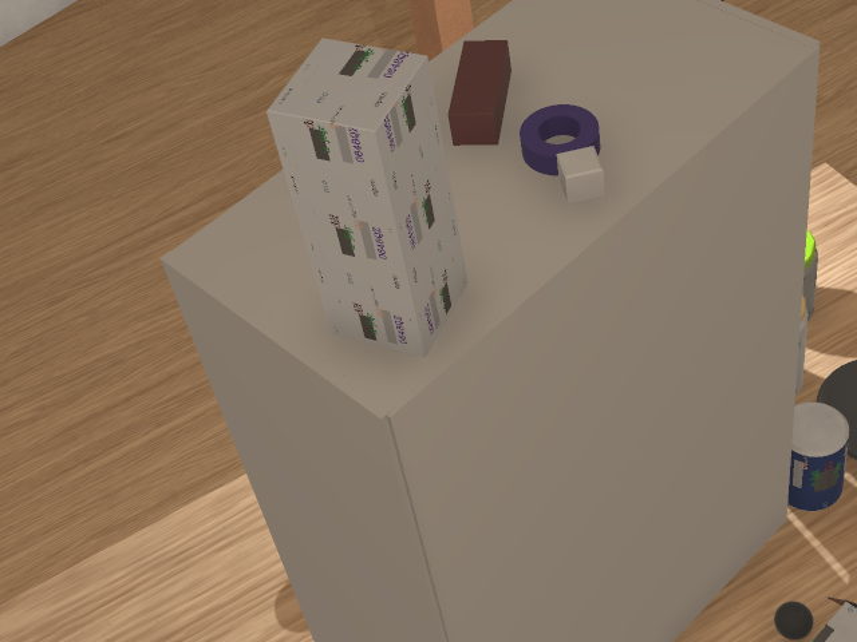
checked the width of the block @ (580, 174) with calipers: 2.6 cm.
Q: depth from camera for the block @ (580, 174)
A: Depth: 84.2 cm.
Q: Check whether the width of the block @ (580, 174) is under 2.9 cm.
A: Yes.
